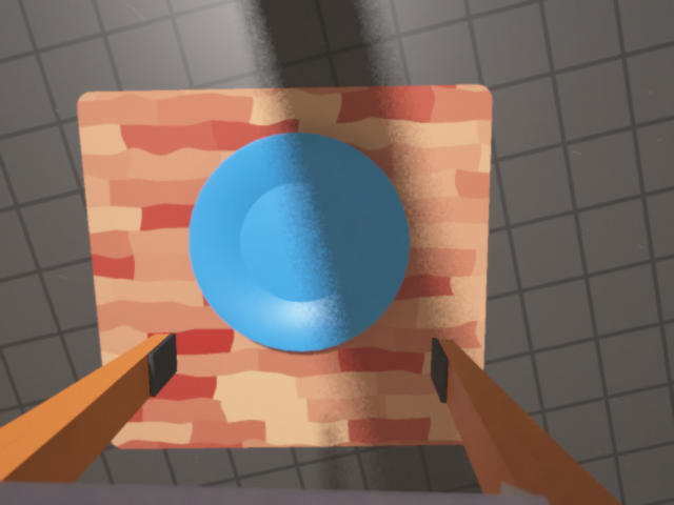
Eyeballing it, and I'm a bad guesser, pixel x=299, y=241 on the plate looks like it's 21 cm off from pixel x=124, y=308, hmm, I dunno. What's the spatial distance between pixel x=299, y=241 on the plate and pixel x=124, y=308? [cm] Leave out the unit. 15
